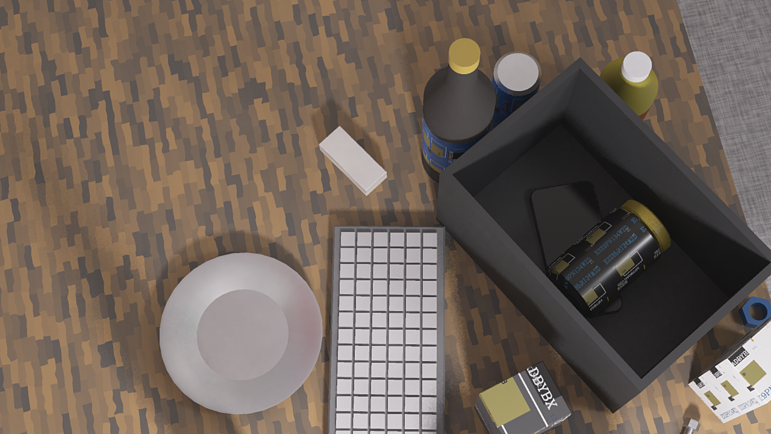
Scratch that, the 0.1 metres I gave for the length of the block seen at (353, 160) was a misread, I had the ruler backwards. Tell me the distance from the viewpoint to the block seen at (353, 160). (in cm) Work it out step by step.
Real size ≈ 8.4 cm
Opposite edges: (328, 136), (377, 185)
Apparent size = √((377 - 328)² + (185 - 136)²) = 69 px
Focal length ≈ 1200 px
Distance from the camera = focal length · real size / apparent size = 1200 · 8.4 / 69 = 146.1 cm
